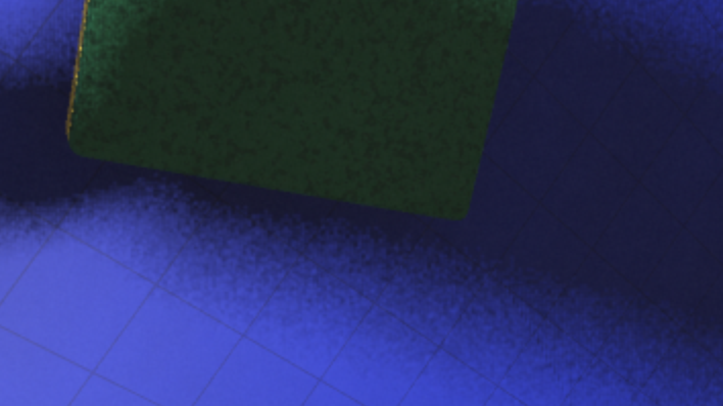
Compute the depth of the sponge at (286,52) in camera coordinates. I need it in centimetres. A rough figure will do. roughly 20 cm
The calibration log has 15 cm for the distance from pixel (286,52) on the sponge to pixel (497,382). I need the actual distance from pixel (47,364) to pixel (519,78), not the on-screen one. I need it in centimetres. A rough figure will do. roughly 17 cm
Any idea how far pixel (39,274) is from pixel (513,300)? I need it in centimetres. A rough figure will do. roughly 16 cm
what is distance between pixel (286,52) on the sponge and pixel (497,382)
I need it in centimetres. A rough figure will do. 15 cm
